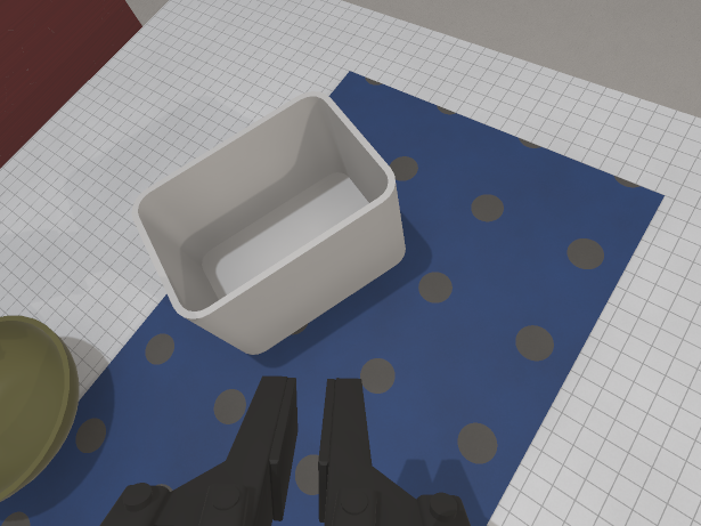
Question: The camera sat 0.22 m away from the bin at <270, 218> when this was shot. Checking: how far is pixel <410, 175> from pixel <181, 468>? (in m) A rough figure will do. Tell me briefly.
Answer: Straight line: 0.16 m.

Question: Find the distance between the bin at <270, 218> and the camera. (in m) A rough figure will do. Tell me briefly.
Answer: Using the given value, 0.22 m.

